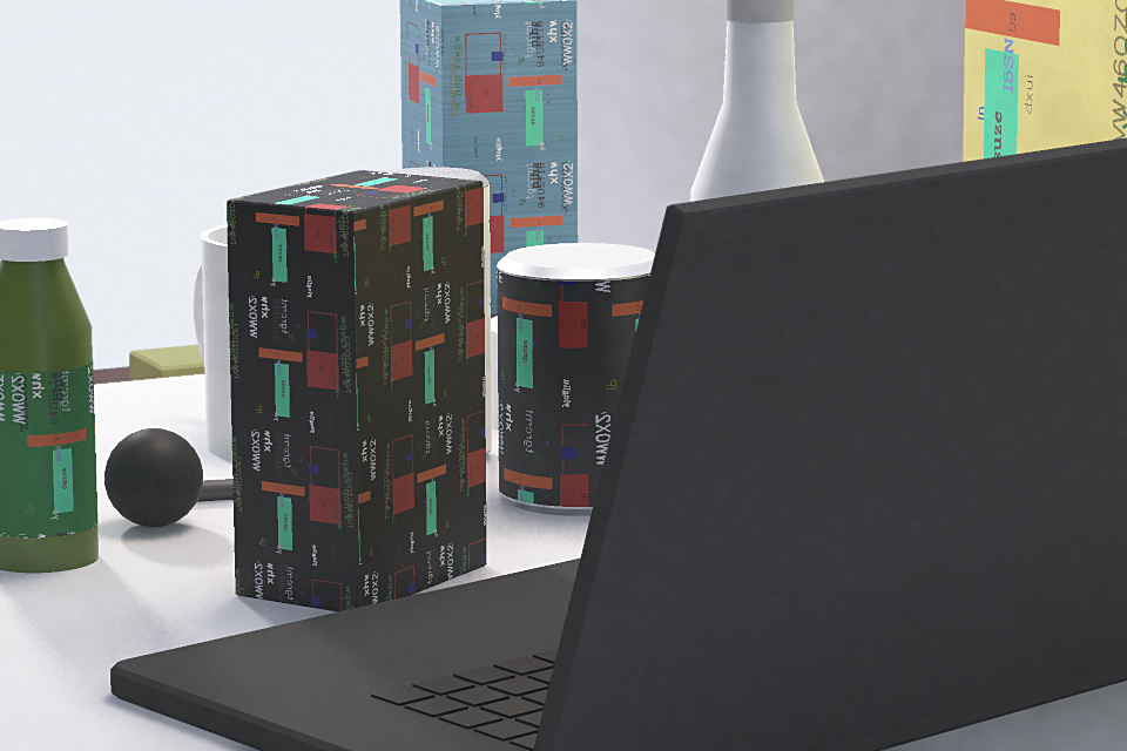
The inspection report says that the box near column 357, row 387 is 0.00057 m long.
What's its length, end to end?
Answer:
It looks closer to 0.18 m, so I'd double-check that 0.00057 m.
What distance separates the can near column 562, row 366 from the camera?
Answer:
Around 1.66 m
